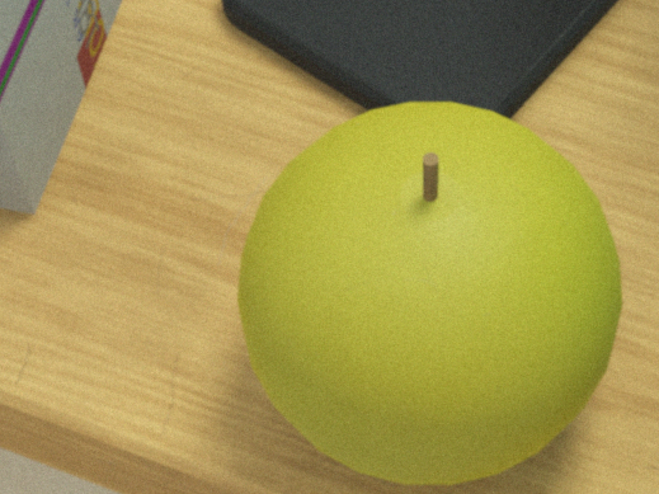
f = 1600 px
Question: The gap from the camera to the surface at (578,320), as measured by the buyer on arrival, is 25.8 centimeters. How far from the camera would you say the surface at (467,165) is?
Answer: The depth is 25.9 centimeters.

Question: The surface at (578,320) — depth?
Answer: According to the information above, 25.8 centimeters.

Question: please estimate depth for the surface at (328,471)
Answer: 29.9 centimeters.

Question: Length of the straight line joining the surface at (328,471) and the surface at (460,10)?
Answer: It comes to 10.8 centimeters.

